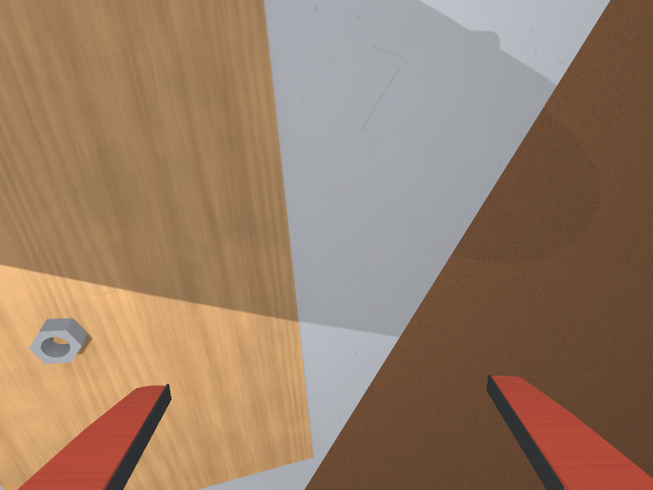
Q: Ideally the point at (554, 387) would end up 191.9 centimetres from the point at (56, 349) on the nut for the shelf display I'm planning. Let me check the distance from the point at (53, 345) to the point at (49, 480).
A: Approximately 30 centimetres.
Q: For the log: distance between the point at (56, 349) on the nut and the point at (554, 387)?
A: Approximately 247.3 centimetres.
